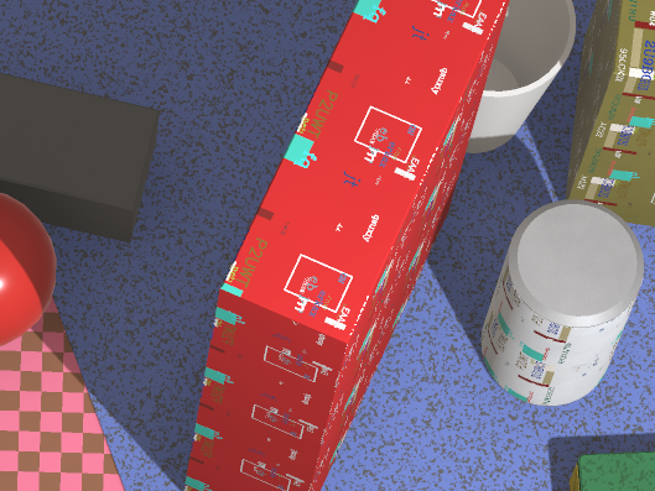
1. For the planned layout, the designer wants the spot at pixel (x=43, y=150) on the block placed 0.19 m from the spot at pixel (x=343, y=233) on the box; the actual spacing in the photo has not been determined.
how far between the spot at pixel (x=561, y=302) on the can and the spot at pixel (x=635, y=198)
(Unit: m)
0.14 m
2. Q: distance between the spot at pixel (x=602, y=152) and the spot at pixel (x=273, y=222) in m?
0.3 m
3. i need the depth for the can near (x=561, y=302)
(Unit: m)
2.29 m
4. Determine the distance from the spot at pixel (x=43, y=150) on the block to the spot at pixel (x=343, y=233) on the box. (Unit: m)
0.3 m
